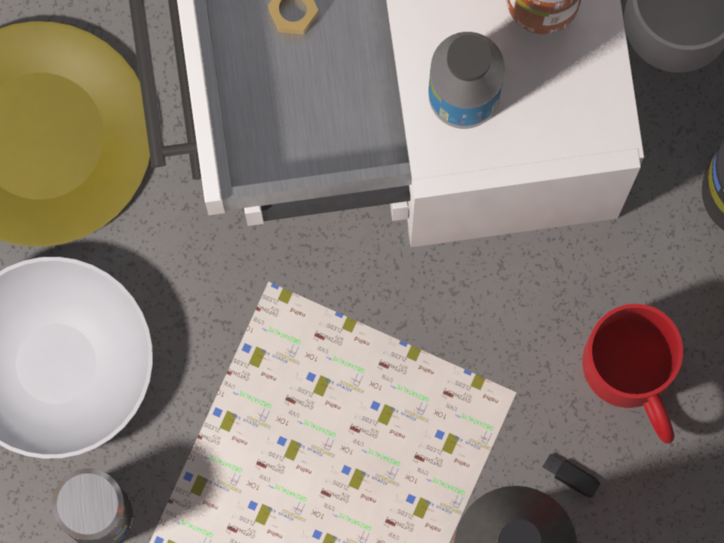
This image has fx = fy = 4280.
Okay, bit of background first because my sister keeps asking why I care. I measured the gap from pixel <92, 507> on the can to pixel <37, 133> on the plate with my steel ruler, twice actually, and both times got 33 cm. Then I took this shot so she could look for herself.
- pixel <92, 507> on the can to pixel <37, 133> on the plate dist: 33 cm.
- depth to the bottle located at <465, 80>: 290 cm.
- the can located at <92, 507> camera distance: 316 cm.
